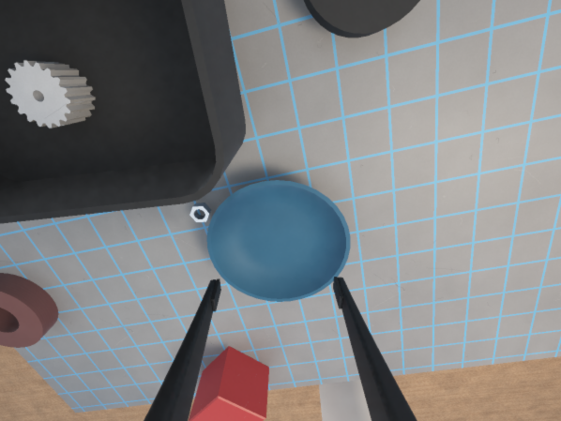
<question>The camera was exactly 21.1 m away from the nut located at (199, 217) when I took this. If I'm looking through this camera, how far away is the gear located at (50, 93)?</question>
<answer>15.4 cm</answer>
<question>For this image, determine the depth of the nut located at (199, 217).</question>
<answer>About 21.1 cm, going by the photo. Is 21.1 m a typo?</answer>
